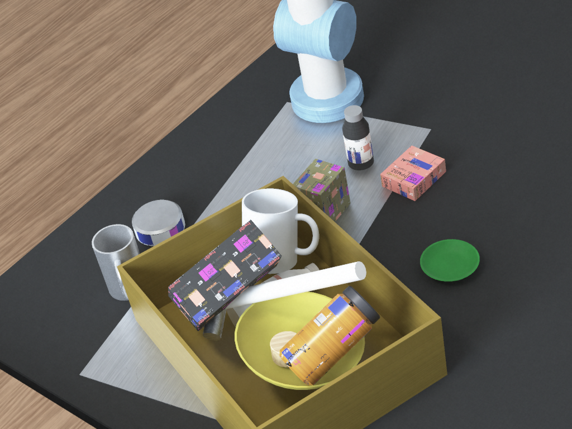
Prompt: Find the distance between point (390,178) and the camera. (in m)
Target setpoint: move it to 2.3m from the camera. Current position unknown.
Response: approximately 2.03m

